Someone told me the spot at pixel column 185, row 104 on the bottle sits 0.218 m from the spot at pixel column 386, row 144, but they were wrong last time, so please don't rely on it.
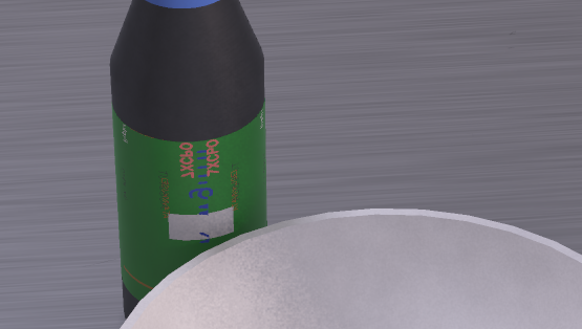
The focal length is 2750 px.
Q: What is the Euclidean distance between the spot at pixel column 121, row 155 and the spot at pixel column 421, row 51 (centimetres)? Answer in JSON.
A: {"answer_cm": 19.2}
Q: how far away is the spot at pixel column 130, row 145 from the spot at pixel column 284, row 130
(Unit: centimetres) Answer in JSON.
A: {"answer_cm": 13.9}
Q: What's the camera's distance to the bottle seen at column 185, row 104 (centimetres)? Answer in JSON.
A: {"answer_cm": 78.7}
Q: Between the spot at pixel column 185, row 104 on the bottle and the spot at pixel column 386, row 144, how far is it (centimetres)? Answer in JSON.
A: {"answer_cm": 15.6}
